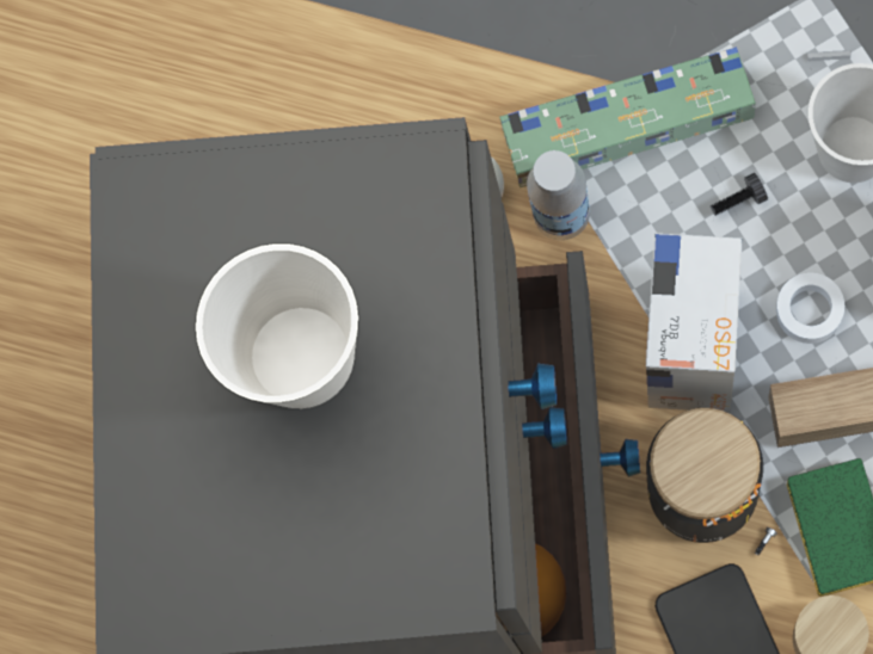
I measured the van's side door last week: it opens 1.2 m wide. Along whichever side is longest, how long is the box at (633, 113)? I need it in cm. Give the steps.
Distance ~ 185.8 cm
Edge pixels: (509, 152), (748, 81)
Apparent size = sqrt((748 - 509)**2 + (152 - 81)**2) = 249 px
Focal length ~ 2450 px
True size = distance * apparent size / focal length = 185.8 * 249 / 2450 = 18.9 cm
